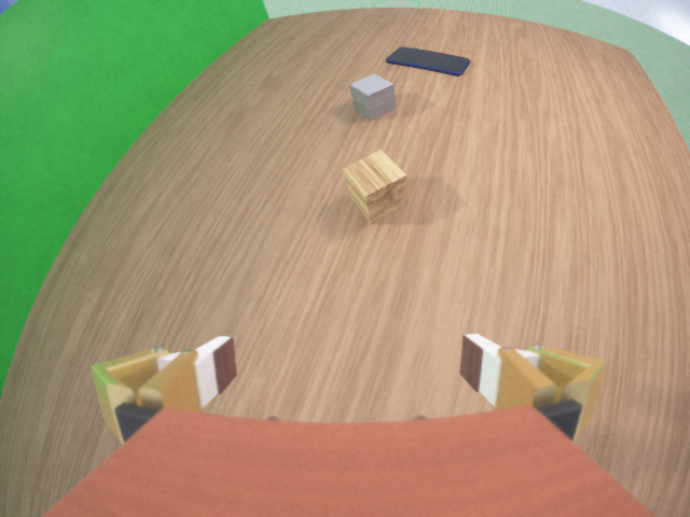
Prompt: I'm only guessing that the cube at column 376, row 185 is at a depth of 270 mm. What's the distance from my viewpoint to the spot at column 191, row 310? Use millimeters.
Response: In camera coordinates, the spot at column 191, row 310 has a depth of 332 mm.

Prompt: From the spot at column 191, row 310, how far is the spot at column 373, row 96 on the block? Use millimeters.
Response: Measured in 3D, the distance from the spot at column 373, row 96 on the block to the spot at column 191, row 310 is 361 mm.

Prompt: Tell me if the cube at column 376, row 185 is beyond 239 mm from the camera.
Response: yes

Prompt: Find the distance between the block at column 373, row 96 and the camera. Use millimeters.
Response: Measured from the camera, the block at column 373, row 96 is 396 mm away.

